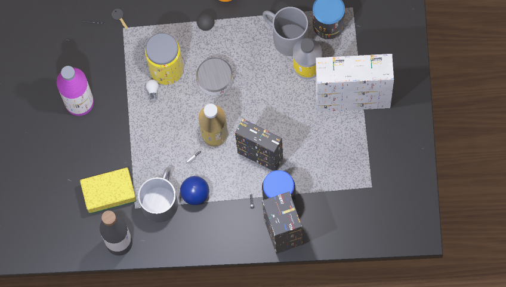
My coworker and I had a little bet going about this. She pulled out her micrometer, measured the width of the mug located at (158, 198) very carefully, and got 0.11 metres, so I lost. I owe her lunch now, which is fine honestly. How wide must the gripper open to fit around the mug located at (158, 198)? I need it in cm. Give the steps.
Physical size: about 11.0 cm (given)
Answer: 11.0 cm
